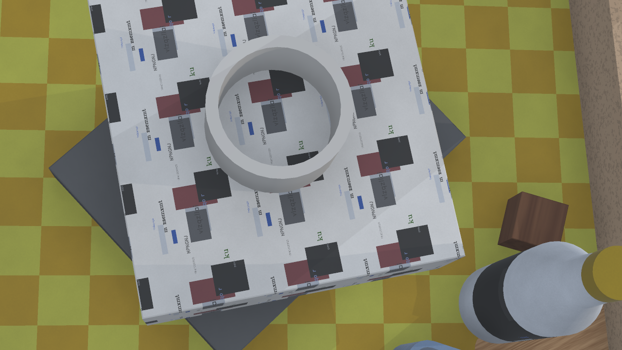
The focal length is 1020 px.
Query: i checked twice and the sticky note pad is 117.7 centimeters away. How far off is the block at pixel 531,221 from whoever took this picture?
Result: Somewhere near 76.4 centimeters.
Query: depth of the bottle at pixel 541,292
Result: 62.5 centimeters from the camera.
